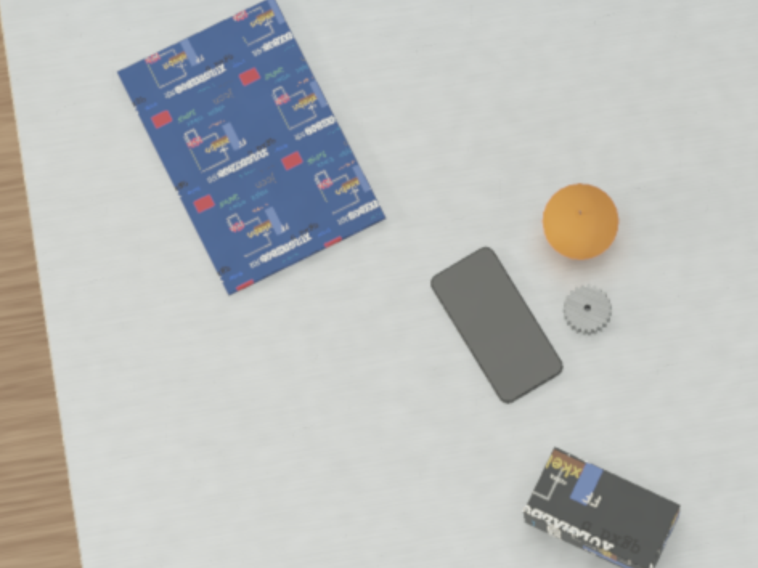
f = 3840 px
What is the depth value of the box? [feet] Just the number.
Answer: 11.7
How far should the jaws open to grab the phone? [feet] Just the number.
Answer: 0.2
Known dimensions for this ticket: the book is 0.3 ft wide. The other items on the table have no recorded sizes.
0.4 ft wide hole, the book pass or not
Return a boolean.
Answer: true
